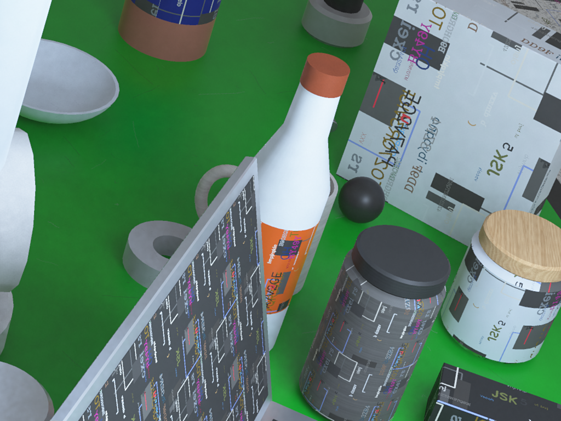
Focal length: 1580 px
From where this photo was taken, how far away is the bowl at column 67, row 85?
138.4 cm.
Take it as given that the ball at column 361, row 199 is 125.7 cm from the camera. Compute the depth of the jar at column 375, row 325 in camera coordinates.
101 cm.
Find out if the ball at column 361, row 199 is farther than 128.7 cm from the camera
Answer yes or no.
No.
